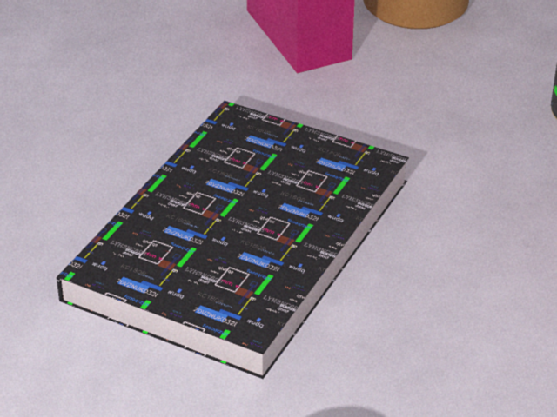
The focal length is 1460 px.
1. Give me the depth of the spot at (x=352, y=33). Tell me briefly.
The spot at (x=352, y=33) sits about 45.6 in away.
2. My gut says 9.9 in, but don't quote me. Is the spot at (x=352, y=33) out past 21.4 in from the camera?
yep
